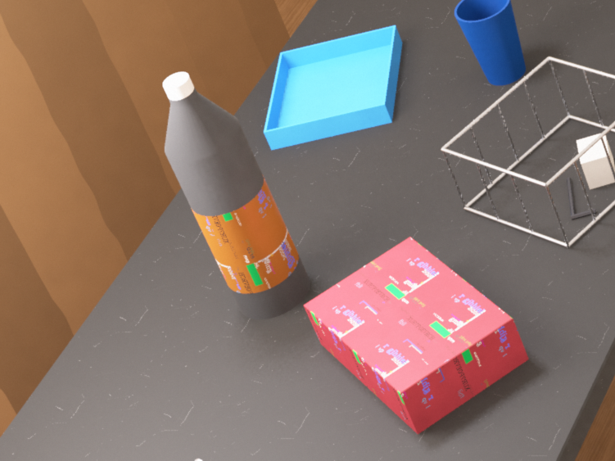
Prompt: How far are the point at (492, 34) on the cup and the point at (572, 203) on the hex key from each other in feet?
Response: 1

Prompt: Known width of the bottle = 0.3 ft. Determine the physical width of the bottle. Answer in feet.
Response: 0.3

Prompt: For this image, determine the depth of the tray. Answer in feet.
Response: 10.3

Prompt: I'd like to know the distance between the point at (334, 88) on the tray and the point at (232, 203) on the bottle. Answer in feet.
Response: 1.7

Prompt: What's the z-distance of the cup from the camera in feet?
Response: 9.8

